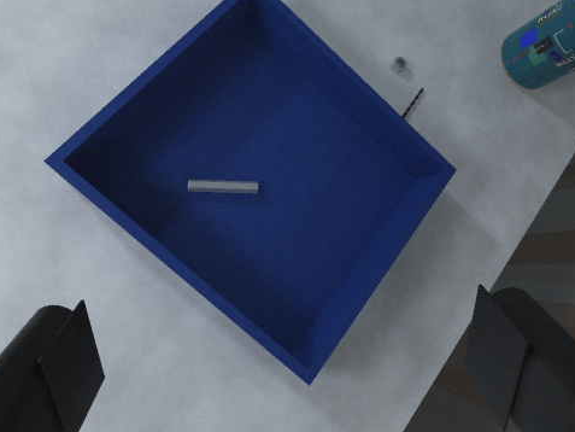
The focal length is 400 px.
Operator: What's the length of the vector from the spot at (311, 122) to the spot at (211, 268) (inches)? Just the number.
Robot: 5.9
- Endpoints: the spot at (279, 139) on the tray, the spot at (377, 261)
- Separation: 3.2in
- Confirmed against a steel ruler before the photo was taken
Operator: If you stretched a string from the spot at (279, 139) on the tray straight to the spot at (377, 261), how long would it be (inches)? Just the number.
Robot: 3.2
